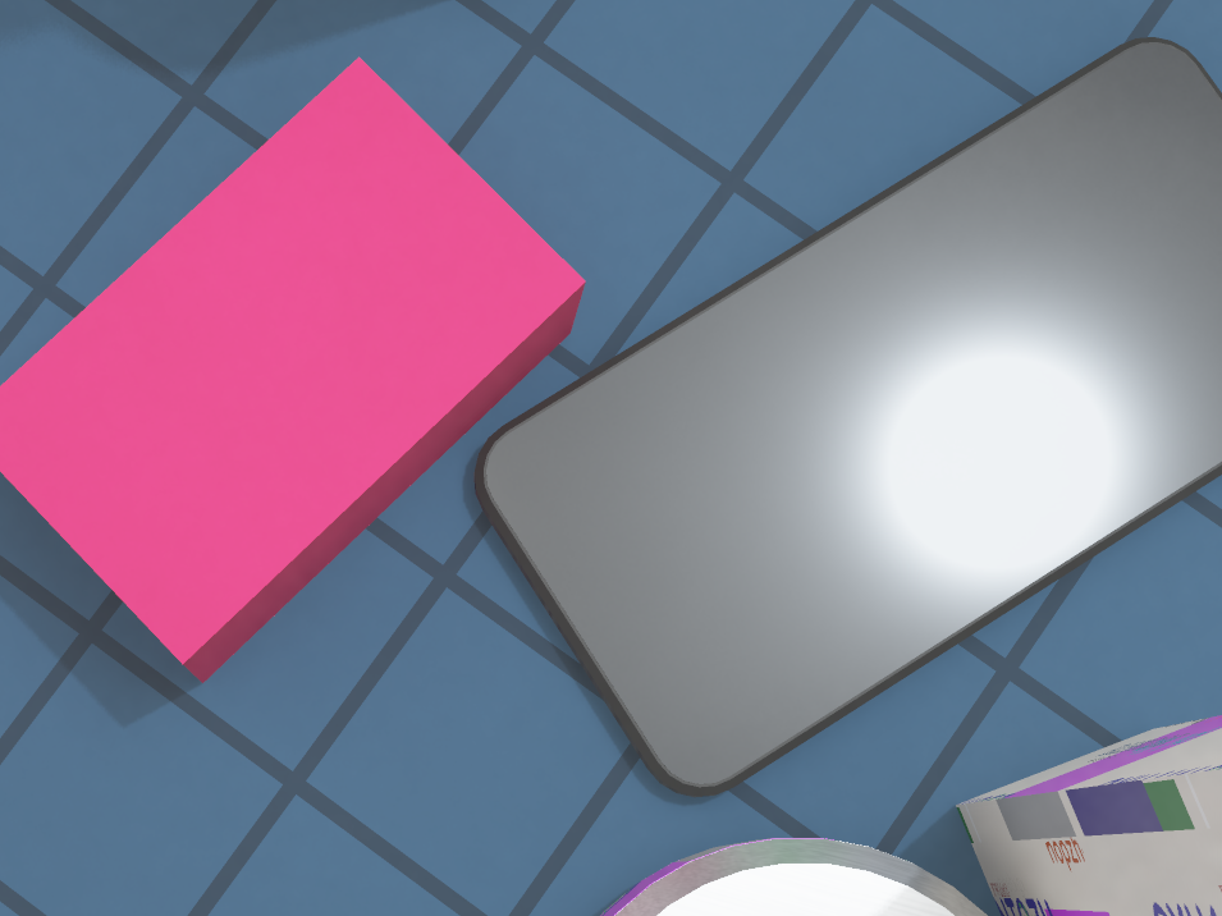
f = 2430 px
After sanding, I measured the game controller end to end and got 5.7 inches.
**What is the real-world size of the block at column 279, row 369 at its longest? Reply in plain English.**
I'd put the block at column 279, row 369 at 3.6 inches.

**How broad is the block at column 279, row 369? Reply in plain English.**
I'd put it at 2.4 inches.

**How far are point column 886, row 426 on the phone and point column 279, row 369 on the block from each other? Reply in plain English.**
Close to 4.3 inches.

